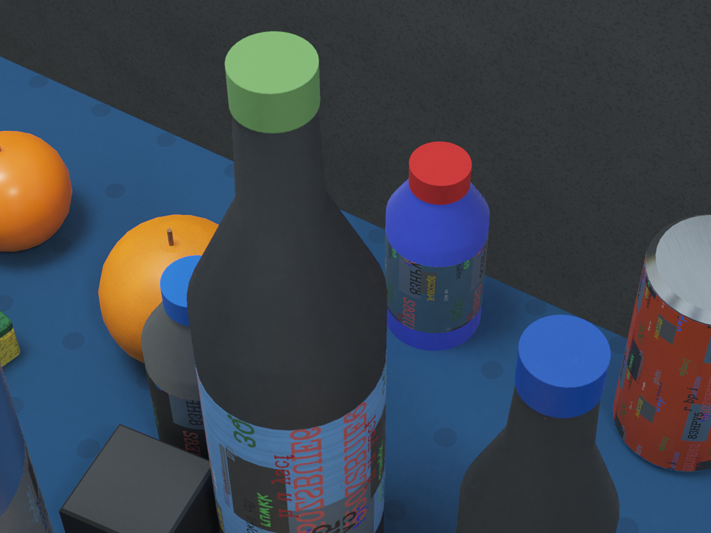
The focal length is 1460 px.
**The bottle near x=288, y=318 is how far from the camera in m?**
Estimated at 0.517 meters.

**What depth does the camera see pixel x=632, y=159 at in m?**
I'd estimate 1.052 meters.

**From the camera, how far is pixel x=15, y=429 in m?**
It's 0.526 meters away.

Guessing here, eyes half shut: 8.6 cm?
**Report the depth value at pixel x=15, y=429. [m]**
Somewhere near 0.526 meters.

